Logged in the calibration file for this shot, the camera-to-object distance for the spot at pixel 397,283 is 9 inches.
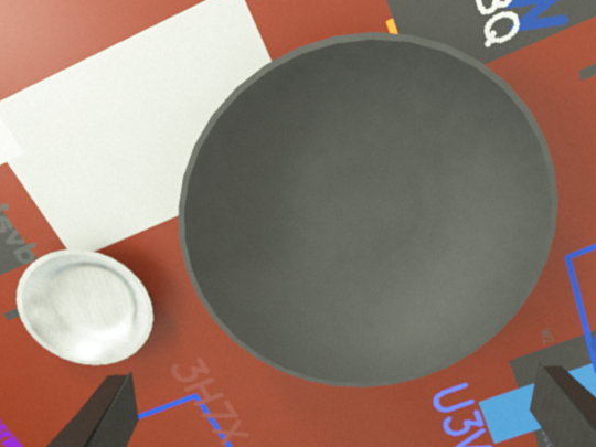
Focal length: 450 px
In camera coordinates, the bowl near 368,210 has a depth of 8.6 inches.
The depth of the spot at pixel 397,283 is 9 inches.
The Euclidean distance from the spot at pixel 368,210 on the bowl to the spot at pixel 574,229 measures 4.2 inches.
